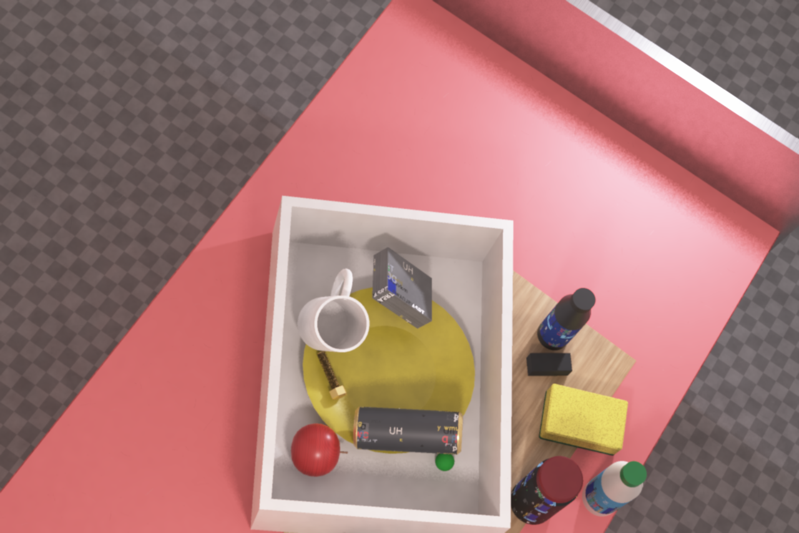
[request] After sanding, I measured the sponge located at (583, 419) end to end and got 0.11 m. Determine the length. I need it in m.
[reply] You said it's 0.11 m.
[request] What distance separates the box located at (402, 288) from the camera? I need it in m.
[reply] That's 1.86 m.
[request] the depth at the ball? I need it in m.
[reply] That's 1.86 m.
